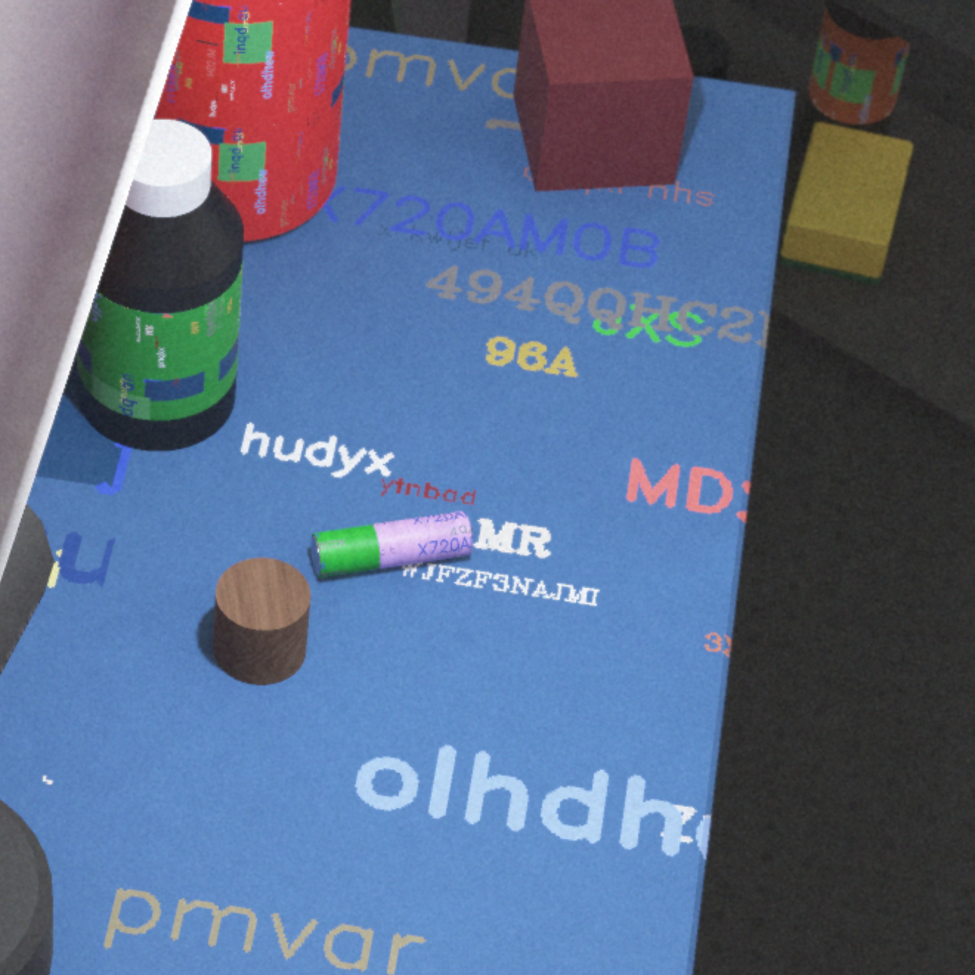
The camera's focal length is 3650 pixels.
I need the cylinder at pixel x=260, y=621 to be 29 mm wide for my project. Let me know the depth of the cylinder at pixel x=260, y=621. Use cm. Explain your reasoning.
Actual span ≈ 2.9 cm
Endpoints: (215, 619), (308, 623)
Span in the image = √((308 − 215)² + (623 − 619)²) = 93 px
Depth = focal length × actual span / span in the image = 3650 × 2.9 / 93 = 113.8 cm
